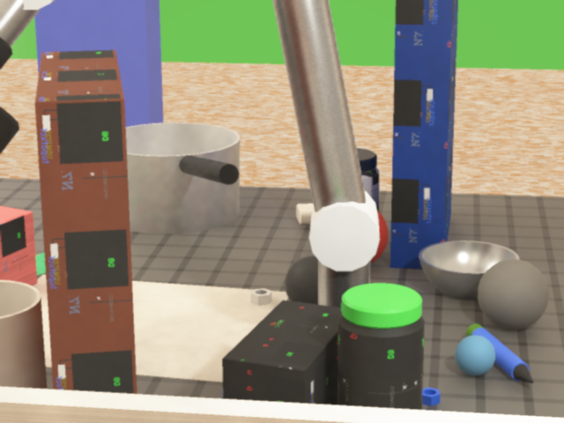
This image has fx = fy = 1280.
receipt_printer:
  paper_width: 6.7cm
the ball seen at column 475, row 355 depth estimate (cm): 109.8
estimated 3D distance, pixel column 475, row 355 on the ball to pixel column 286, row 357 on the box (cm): 20.7
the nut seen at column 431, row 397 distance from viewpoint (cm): 105.7
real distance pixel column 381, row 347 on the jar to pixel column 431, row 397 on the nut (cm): 12.6
